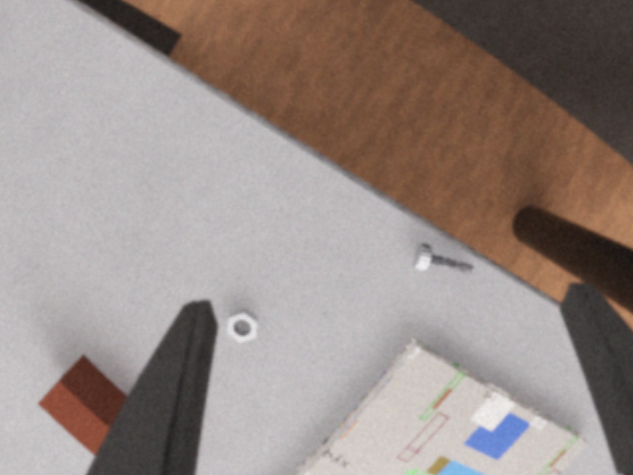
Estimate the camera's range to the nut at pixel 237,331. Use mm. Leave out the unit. 289
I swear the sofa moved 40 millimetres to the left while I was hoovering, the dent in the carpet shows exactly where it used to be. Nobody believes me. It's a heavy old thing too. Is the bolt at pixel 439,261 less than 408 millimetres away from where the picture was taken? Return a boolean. true
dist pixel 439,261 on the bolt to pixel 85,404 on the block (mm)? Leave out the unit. 220
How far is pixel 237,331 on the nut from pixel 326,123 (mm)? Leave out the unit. 779
